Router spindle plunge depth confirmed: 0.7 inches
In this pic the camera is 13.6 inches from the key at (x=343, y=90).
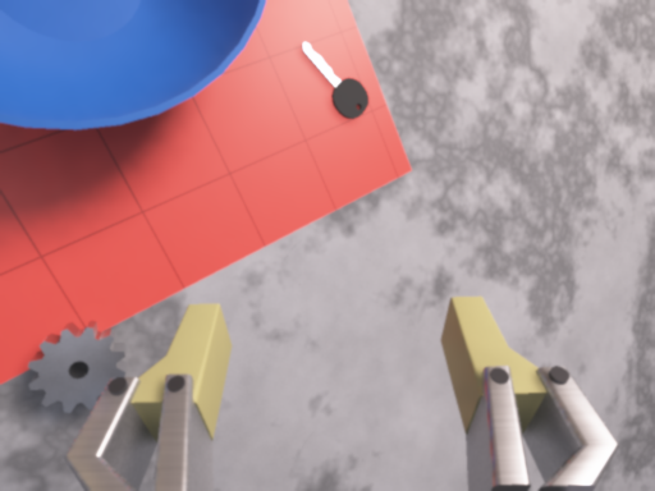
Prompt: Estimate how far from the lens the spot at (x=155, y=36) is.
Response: About 11.2 inches

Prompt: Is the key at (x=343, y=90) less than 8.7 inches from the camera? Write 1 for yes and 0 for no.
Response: 0

